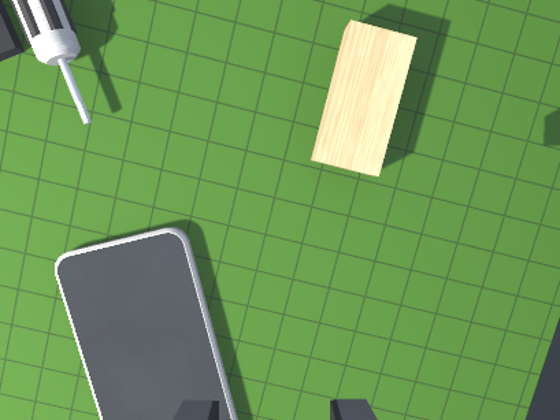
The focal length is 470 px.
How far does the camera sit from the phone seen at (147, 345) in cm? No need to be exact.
Maybe 24 cm.
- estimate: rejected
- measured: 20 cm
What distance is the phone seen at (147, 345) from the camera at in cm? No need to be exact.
No need to estimate: it's 20 cm.
